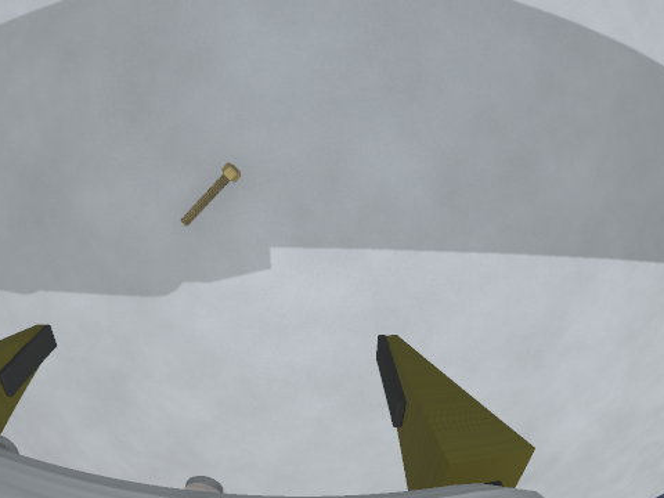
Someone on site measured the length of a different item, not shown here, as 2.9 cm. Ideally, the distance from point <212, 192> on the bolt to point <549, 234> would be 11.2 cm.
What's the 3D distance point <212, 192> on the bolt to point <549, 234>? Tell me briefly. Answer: I get 13.9 cm.
